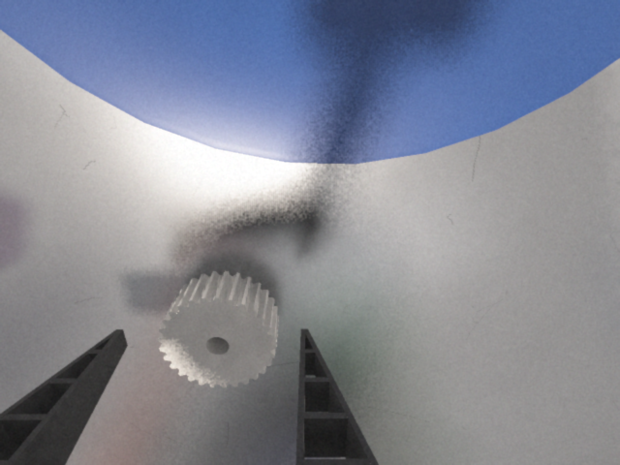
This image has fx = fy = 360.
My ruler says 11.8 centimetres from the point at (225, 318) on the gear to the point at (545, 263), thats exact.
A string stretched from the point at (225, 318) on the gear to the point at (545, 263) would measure 11.8 centimetres.
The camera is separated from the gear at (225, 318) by 12.3 centimetres.
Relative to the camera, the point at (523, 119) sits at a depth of 11.3 centimetres.
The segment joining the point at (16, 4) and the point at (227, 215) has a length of 7.4 centimetres.
